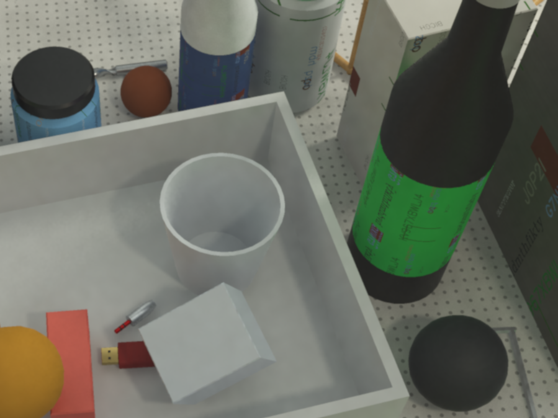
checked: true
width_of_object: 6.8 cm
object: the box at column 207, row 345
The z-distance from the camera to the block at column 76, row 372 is 65.9 cm.
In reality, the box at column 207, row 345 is 6.8 cm wide.
